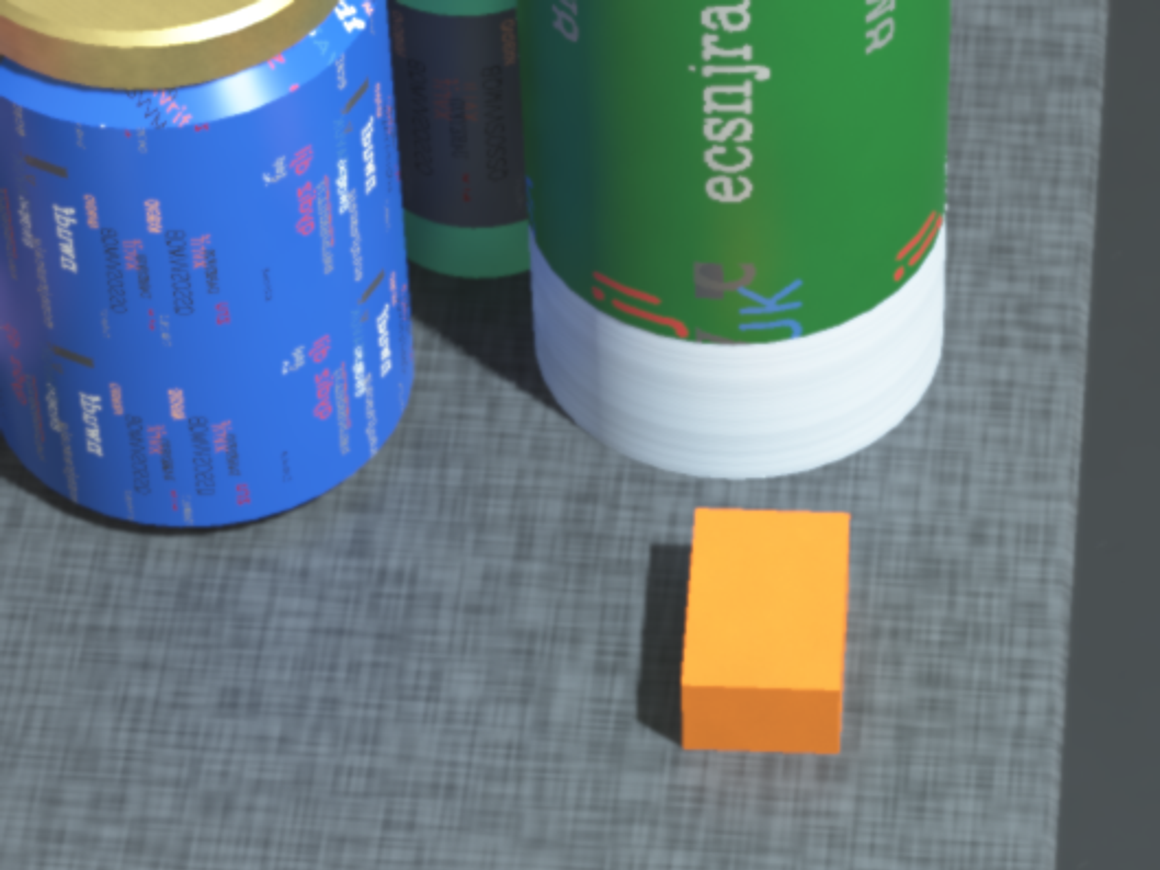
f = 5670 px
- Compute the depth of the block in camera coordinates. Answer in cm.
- Its depth is about 113.8cm.
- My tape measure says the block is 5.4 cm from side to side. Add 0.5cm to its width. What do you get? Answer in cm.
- That would be 5.9cm.
